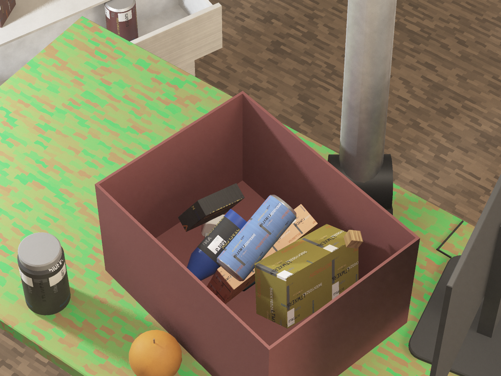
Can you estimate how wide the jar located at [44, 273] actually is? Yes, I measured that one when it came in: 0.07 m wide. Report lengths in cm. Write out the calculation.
True span = 7.0 cm (from the question)
So the width is 7.0 cm.
